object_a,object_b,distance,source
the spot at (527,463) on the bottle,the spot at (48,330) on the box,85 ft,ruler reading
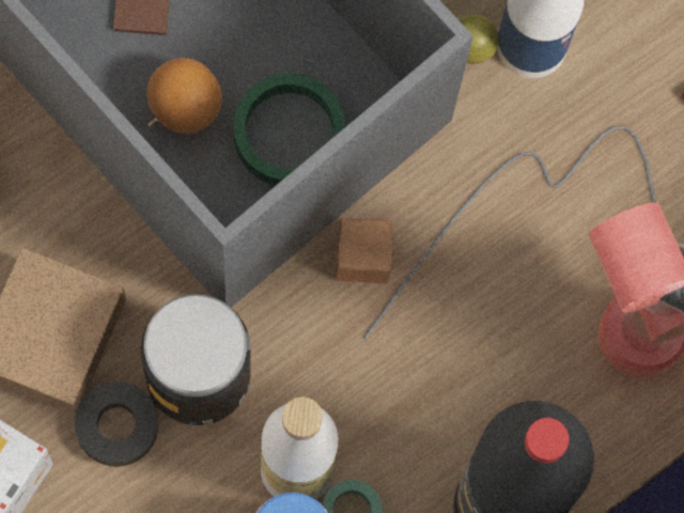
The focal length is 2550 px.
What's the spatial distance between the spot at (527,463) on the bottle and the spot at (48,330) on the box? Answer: Roughly 1.5 ft. The 85 ft figure must have the wrong number or unit.
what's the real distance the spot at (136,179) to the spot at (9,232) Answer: 0.5 ft.
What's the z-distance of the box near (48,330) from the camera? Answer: 6.9 ft.
